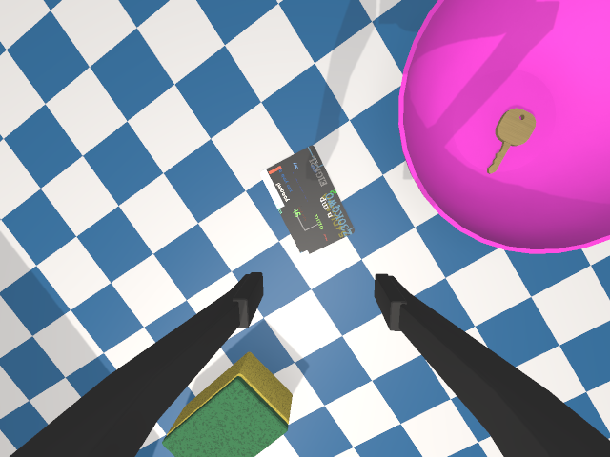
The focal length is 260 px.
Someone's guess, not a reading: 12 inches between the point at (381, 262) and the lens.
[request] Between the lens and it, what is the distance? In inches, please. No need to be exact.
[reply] 9
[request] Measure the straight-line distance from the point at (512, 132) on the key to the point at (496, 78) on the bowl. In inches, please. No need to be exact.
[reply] 2
